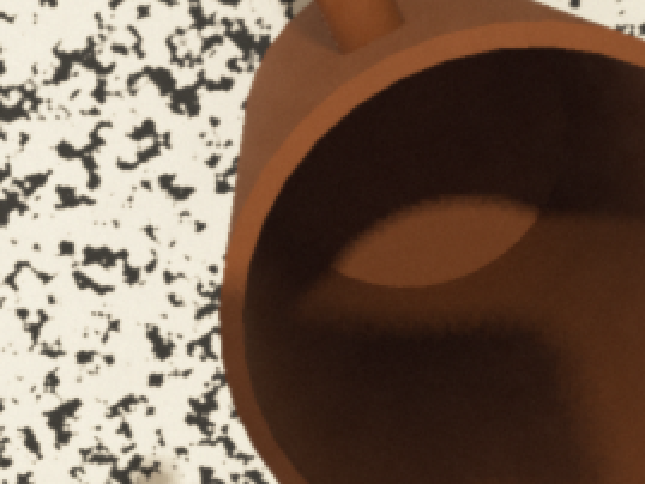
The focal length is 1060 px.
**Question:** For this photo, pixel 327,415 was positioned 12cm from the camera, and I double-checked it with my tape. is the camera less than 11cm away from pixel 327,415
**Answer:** Nope

